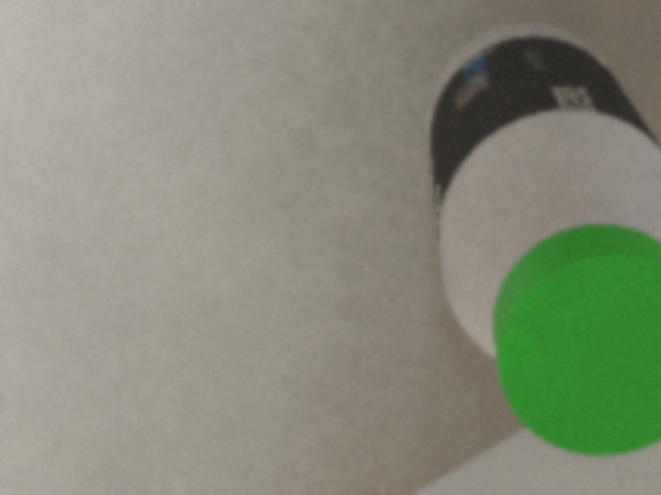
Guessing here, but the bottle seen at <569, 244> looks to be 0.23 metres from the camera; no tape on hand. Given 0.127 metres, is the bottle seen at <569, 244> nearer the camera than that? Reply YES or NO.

NO.

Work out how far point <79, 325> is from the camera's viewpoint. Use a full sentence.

In camera coordinates, point <79, 325> has a depth of 0.325 metres.

